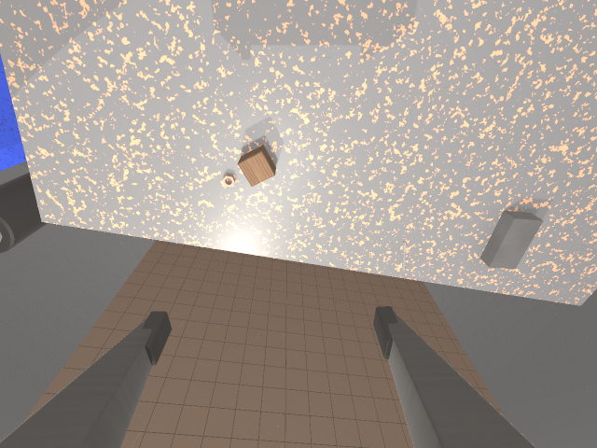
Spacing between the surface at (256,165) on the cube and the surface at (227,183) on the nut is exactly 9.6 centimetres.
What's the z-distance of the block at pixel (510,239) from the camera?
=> ~64.8 centimetres.
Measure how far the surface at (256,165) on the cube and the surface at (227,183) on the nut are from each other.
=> 9.6 centimetres.
